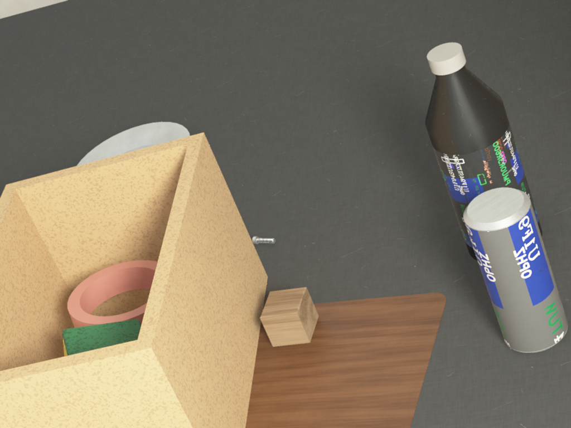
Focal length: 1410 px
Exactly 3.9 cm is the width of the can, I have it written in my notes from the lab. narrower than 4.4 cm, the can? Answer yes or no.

Yes

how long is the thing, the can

10.4 cm

